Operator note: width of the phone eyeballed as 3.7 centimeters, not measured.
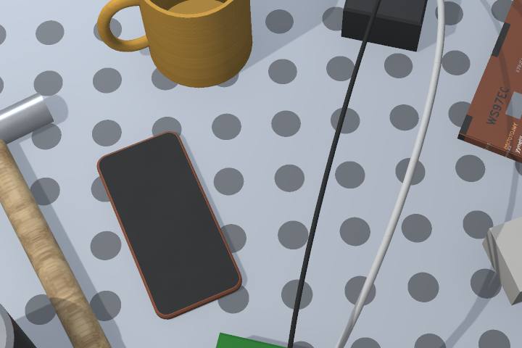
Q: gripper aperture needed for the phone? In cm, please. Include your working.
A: Distance ≈ 87.3 cm
Opposite edges: (127, 241), (210, 207)
Apparent size = √((210 - 127)² + (241 - 207)²) = 90 px
Focal length ≈ 1100 px
Real size = distance × apparent size / focal length = 87.3 × 90 / 1100 = 7.1 cm
